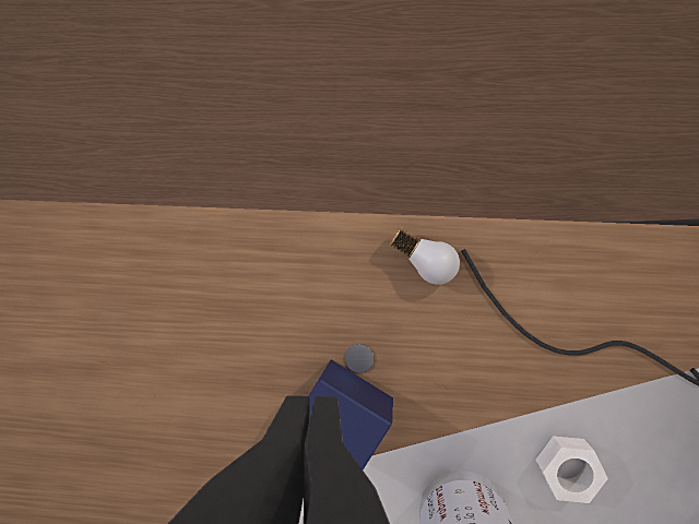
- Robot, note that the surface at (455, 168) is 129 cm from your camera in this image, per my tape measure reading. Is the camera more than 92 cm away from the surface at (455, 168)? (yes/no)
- yes
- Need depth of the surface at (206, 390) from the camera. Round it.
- 43 cm
